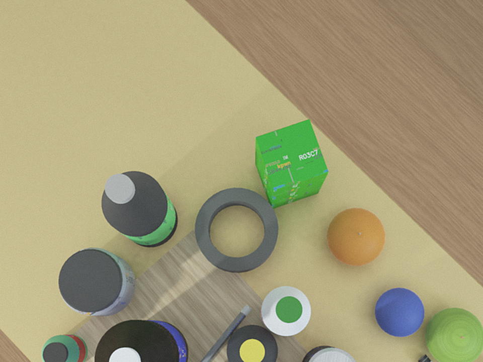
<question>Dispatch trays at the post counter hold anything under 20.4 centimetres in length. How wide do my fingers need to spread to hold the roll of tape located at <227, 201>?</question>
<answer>about 11.1 centimetres</answer>
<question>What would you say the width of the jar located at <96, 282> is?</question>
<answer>about 8.4 centimetres</answer>
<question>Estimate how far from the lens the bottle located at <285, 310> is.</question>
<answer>about 99.4 centimetres</answer>
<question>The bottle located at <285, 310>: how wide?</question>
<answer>about 5.8 centimetres</answer>
